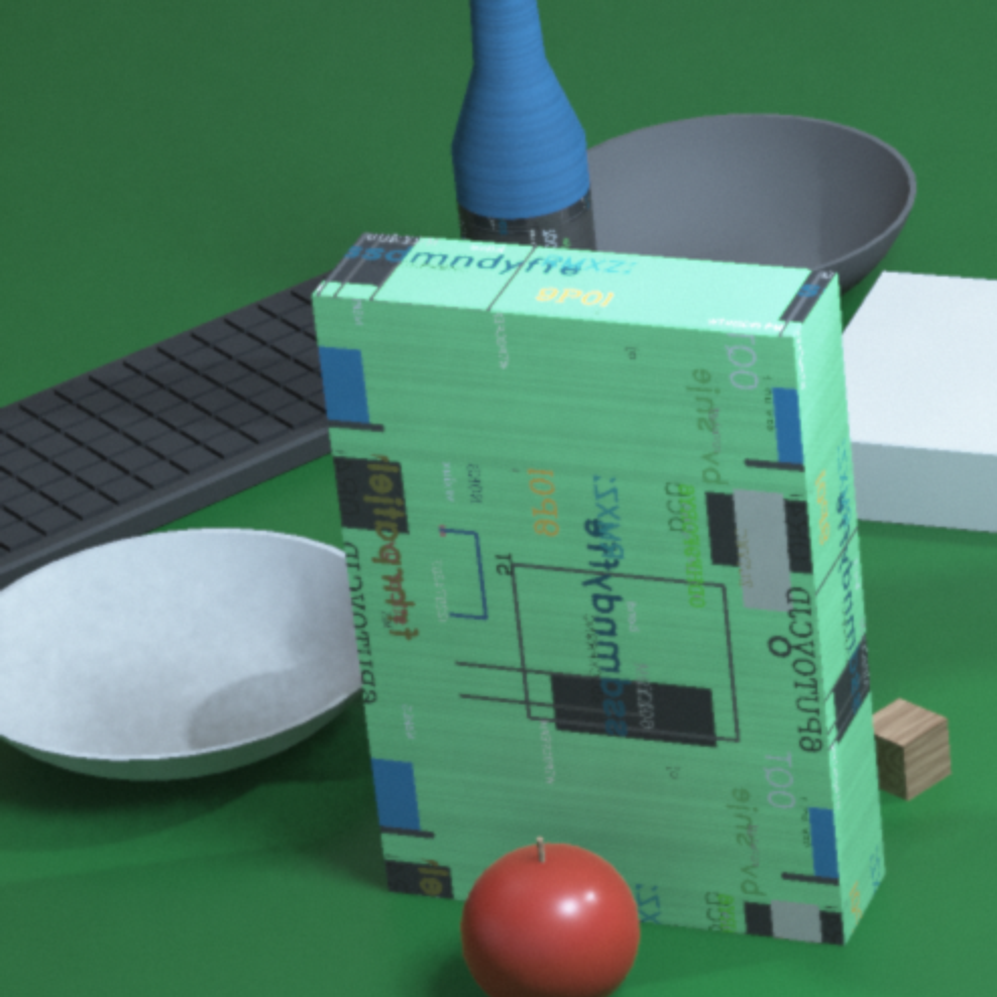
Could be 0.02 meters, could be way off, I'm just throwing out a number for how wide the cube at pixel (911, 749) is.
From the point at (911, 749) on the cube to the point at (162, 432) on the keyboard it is 0.46 meters.
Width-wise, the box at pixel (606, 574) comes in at 0.2 meters.
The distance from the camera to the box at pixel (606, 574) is 2.34 meters.
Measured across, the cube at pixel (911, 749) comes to 0.03 meters.
